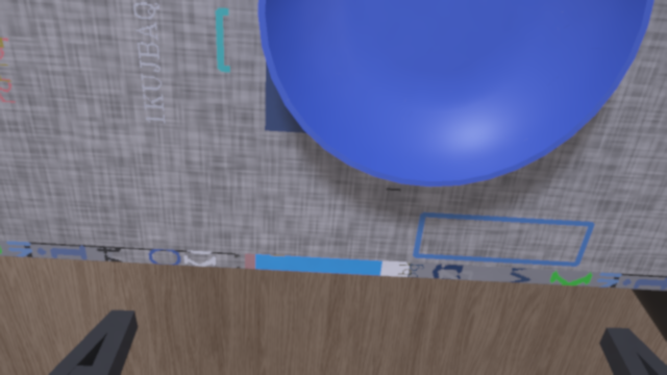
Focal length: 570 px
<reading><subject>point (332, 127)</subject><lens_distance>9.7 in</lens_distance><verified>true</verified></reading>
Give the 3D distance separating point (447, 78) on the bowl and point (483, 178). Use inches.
1.9 in
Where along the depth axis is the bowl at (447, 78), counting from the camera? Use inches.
10.1 in
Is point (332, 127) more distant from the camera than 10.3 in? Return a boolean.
false
